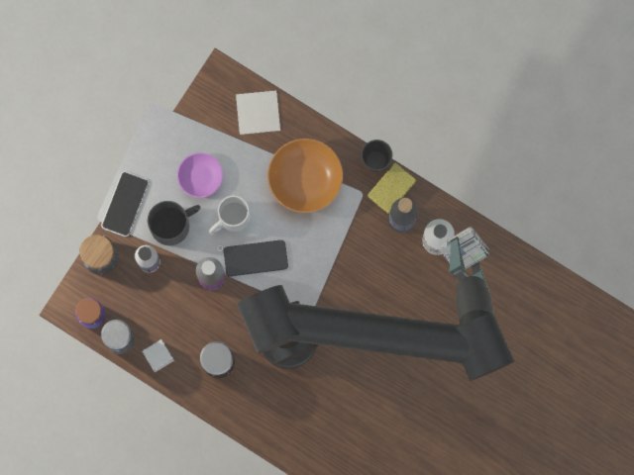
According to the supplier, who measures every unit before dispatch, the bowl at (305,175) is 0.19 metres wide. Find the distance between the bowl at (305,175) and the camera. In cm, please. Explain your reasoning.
Actual span ≈ 19.0 cm (given)
Edge pixels: (279, 201), (330, 149)
Span in pixels = √((330 − 279)² + (201 − 149)²) = 73 px
Focal length ≈ 2400 px
Depth = focal length × actual span / span in pixels = 2400 × 19.0 / 73 = 624.7 cm
